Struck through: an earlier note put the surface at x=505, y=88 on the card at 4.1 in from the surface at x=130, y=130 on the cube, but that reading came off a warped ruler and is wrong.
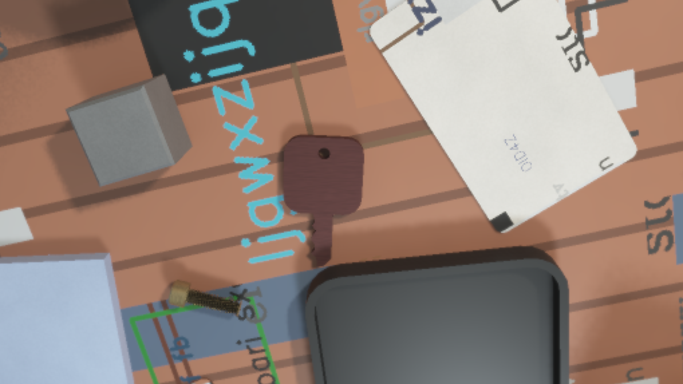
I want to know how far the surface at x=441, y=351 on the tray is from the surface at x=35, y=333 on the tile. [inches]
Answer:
6 in
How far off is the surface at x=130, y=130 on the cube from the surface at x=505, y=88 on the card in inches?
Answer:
4.7 in
